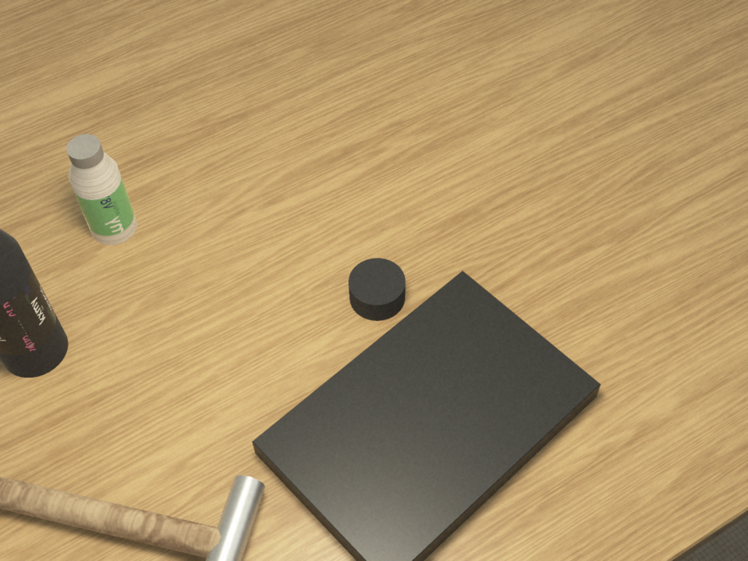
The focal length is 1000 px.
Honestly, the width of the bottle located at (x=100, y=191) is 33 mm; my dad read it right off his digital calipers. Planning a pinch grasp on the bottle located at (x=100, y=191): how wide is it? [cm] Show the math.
Physical span ≈ 3.3 cm (your figure)
So the width is 3.3 cm.
